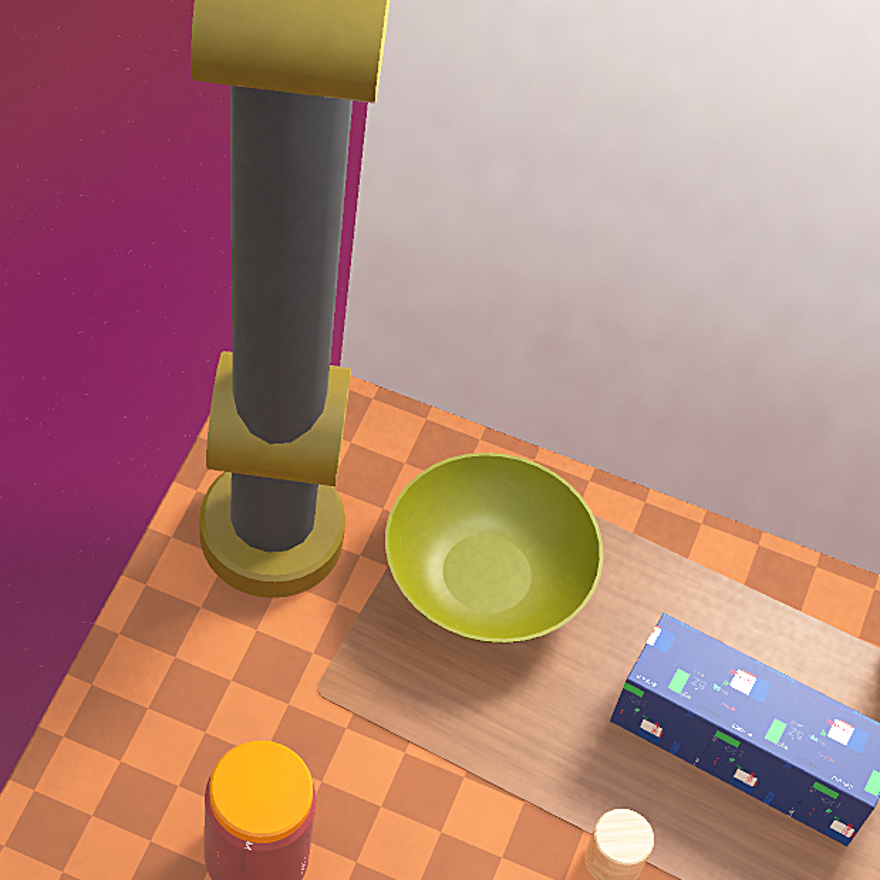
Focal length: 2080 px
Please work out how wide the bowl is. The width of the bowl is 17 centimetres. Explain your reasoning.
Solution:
Actual size ≈ 17.0 cm (given)
Answer: 17.0 cm
